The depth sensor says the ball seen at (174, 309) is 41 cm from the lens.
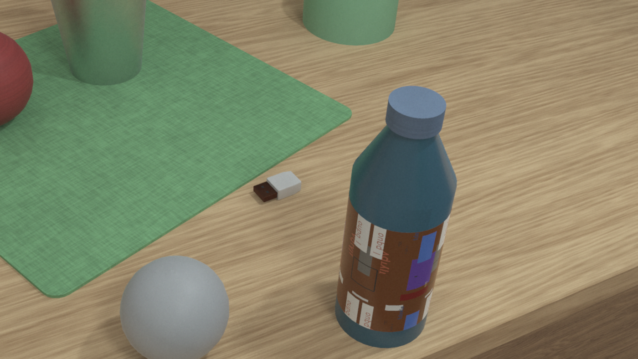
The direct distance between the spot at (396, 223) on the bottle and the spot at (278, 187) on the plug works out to 16 cm.
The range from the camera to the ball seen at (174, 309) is 41 cm.
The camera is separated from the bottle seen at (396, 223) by 41 cm.
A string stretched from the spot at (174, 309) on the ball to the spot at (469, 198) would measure 24 cm.
